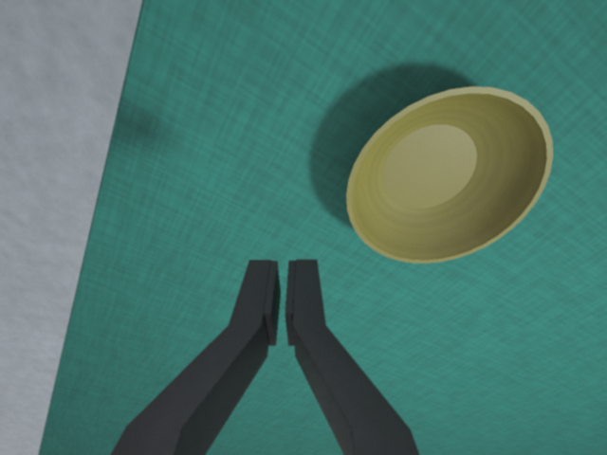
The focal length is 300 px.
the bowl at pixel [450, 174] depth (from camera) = 20.8 centimeters
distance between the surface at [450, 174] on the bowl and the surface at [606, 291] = 21.8 centimeters
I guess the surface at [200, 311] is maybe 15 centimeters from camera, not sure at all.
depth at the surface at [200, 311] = 30.3 centimeters
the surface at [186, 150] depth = 20.3 centimeters
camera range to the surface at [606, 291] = 28.3 centimeters
